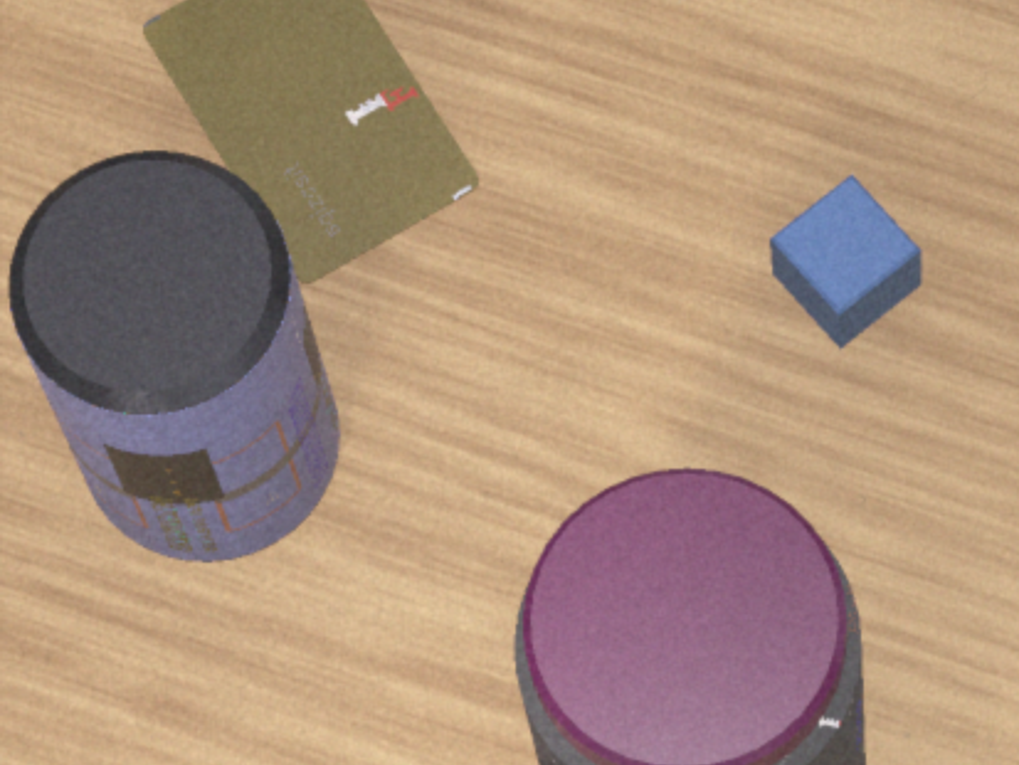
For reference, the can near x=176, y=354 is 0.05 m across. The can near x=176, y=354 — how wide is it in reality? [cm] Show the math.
Real size ≈ 5.0 cm (from the question)
So the width is 5.0 cm.
